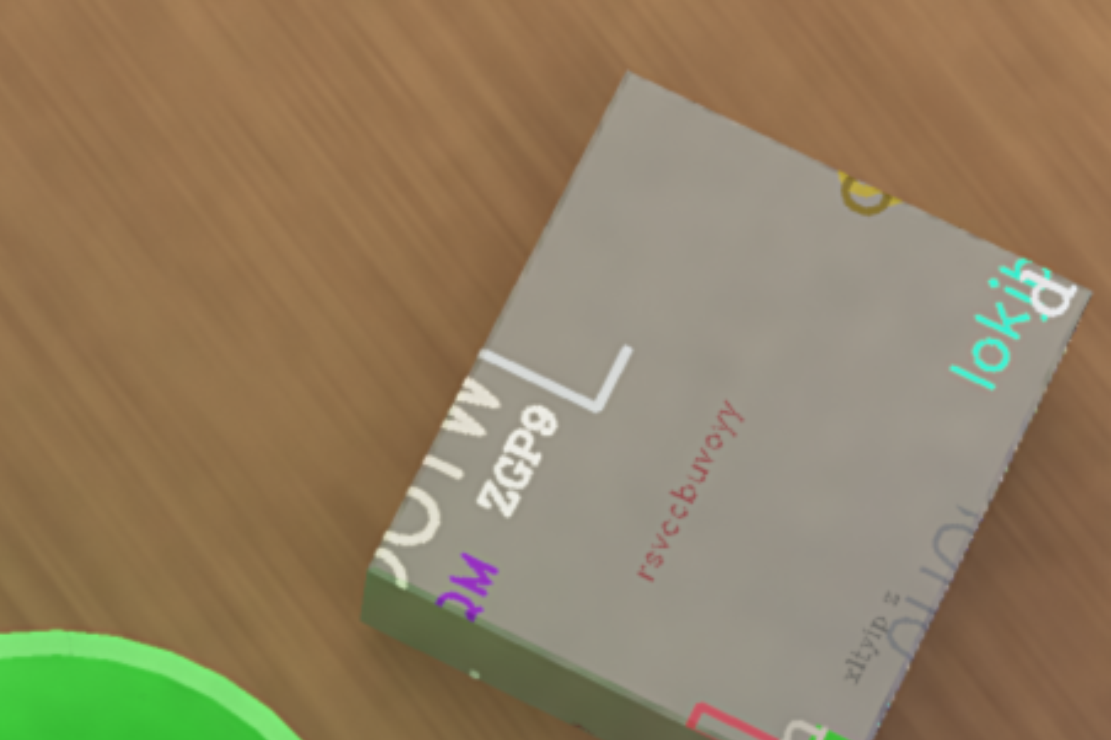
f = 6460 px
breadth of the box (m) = 0.071
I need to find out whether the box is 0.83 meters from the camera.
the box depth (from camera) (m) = 0.874
